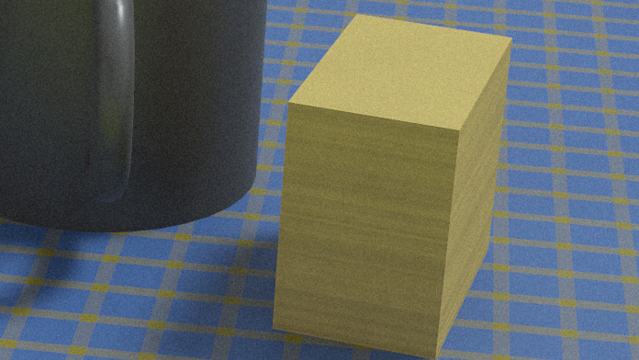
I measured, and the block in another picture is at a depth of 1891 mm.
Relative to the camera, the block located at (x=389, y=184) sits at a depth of 512 mm.
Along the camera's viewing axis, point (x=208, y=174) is 584 mm out.
